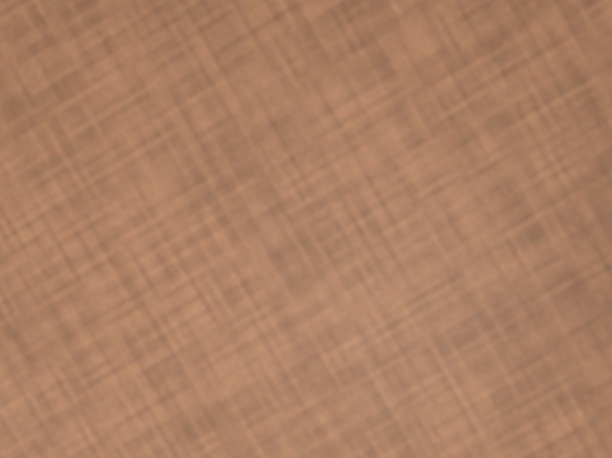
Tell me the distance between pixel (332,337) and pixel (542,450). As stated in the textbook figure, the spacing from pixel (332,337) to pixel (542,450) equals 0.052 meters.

0.052 meters

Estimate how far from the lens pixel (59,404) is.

0.2 meters

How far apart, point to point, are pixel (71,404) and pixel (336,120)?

0.086 meters

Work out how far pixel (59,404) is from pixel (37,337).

0.016 meters

